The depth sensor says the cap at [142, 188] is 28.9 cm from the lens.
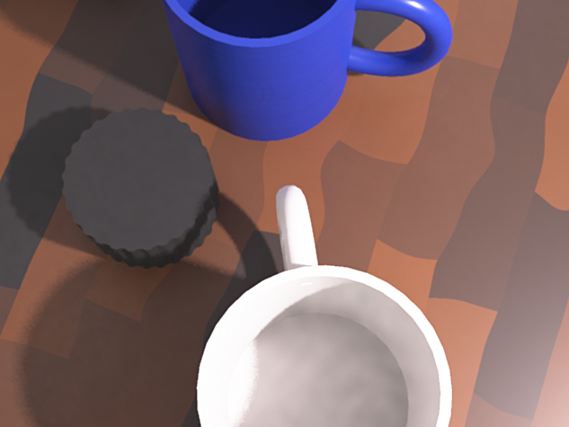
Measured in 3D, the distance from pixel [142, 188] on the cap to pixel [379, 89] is 10.3 cm.
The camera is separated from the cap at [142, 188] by 28.9 cm.
